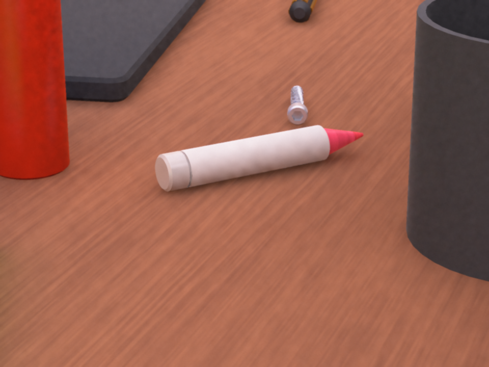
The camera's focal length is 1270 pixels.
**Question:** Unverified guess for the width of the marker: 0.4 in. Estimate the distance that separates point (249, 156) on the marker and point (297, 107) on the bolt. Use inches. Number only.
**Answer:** 2.8

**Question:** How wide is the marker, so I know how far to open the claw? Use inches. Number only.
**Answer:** 0.6

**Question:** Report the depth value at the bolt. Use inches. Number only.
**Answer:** 22.6

